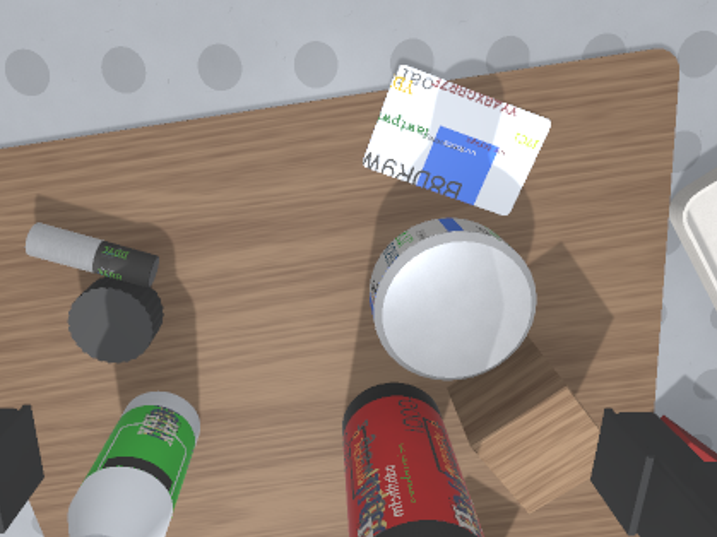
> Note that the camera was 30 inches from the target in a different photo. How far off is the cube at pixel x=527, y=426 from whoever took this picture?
The depth at the cube at pixel x=527, y=426 is 11.1 inches.
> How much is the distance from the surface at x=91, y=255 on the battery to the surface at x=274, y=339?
As the crow flies, the surface at x=91, y=255 on the battery to the surface at x=274, y=339 is 4.4 inches.
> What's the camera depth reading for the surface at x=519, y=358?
The camera sees the surface at x=519, y=358 at a depth of 12.4 inches.
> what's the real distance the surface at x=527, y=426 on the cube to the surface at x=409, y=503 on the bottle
The 3D distance between the surface at x=527, y=426 on the cube and the surface at x=409, y=503 on the bottle comes to 3.1 inches.
